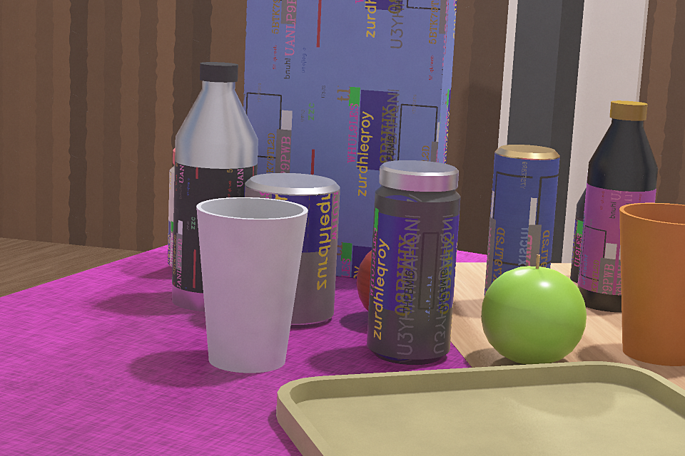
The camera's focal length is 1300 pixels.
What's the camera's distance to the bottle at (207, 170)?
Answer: 1012 millimetres.
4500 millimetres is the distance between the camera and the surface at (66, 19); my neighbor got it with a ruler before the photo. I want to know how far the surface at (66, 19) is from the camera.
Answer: 4500 millimetres.
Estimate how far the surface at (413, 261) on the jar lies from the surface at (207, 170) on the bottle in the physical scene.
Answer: 200 millimetres.
